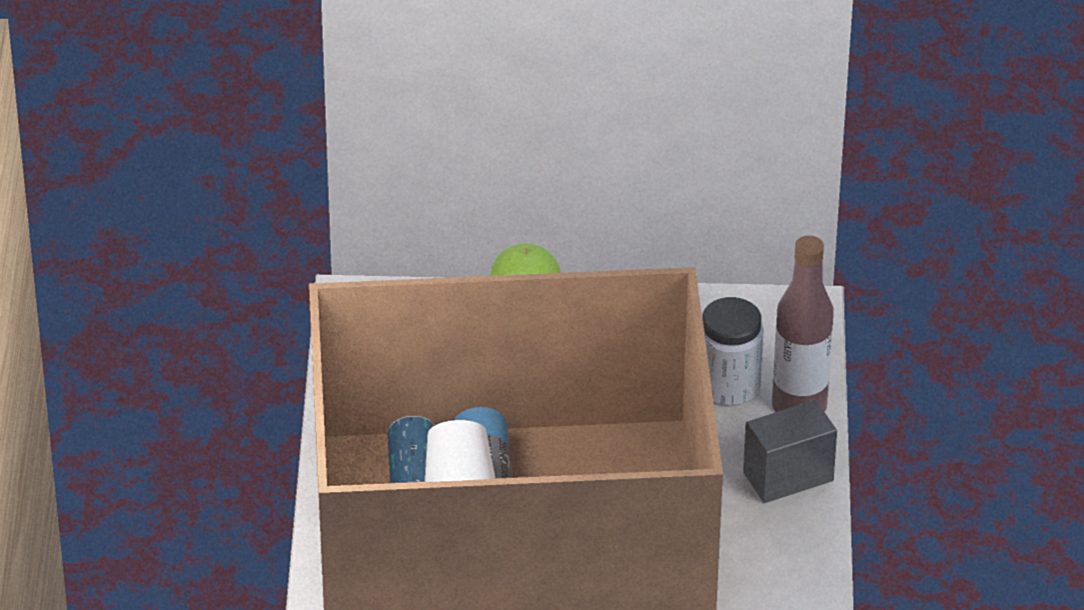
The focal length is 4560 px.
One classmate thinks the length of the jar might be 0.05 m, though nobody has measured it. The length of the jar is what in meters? Around 0.12 m.
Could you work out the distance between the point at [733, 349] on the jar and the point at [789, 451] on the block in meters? Around 0.14 m.
